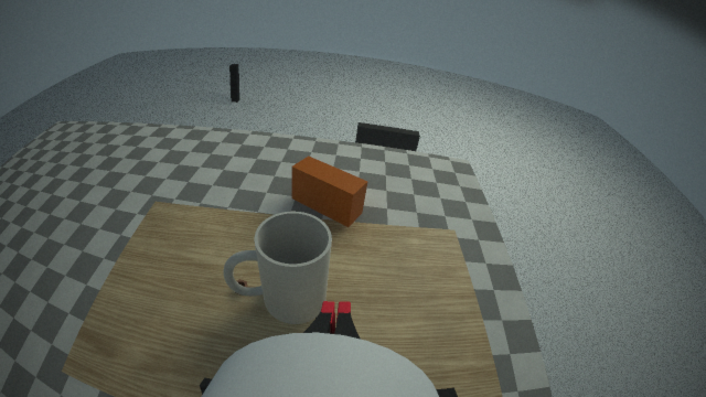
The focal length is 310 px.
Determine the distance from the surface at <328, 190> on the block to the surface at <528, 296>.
1136 mm
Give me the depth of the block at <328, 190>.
434 mm
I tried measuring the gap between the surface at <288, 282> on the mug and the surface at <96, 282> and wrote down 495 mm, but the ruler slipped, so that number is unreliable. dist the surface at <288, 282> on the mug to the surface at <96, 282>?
281 mm
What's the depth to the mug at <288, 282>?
268 mm
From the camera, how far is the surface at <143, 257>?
347 mm
